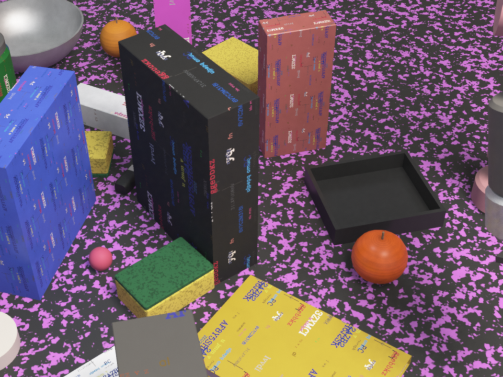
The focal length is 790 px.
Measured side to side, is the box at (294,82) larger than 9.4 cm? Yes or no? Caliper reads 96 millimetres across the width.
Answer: Yes.
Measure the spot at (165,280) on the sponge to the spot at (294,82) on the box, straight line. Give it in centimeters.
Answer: It comes to 32.6 cm.
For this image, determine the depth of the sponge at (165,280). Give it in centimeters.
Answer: That's 90.4 cm.
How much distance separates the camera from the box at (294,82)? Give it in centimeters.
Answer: 103.9 cm from the camera.
